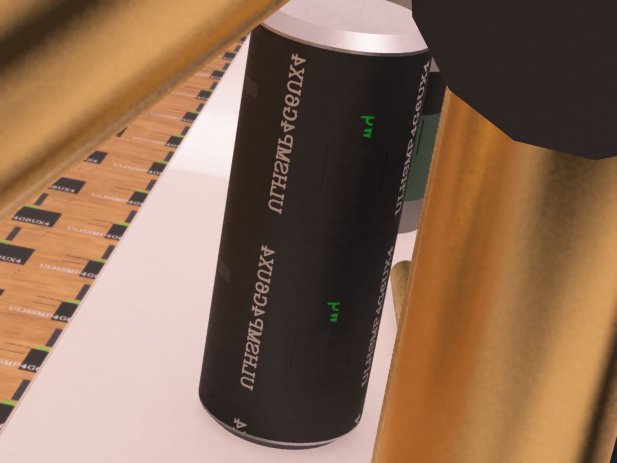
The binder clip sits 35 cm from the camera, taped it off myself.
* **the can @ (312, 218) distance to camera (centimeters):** 43.1
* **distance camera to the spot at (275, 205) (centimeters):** 43.2
